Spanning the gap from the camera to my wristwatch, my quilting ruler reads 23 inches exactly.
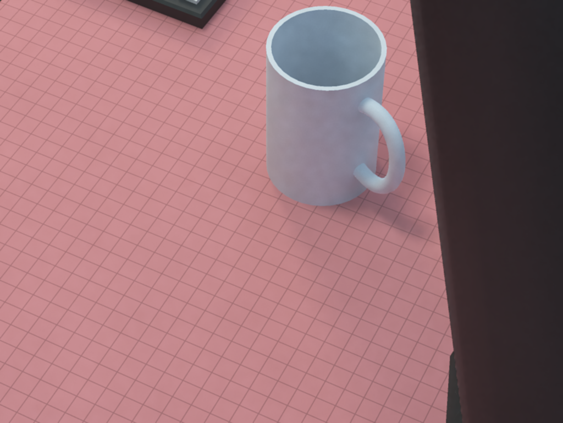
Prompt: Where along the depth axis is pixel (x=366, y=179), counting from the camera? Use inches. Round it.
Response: 35

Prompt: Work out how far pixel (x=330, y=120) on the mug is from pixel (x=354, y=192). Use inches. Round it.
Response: 3

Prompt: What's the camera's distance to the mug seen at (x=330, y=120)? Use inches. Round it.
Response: 33

